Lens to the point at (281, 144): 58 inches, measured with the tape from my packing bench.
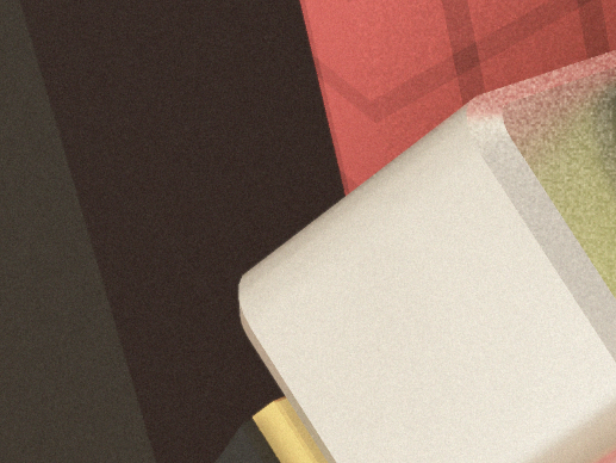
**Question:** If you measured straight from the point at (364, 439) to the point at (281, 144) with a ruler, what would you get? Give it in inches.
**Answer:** Straight line: 37 inches.

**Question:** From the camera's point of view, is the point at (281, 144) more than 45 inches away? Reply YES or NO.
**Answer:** YES

